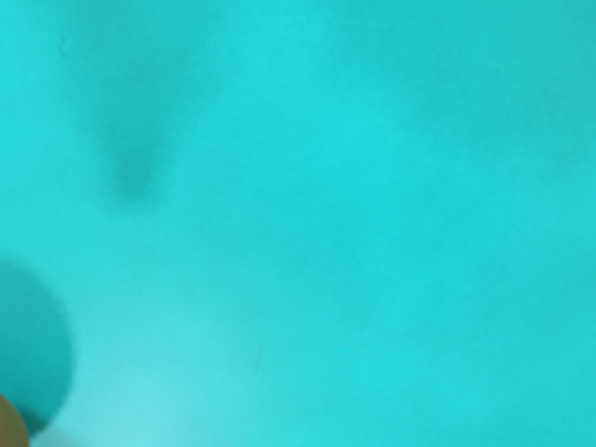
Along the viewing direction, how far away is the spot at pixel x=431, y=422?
Roughly 172 millimeters.
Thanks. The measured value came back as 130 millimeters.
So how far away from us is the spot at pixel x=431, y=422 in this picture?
130 millimeters.
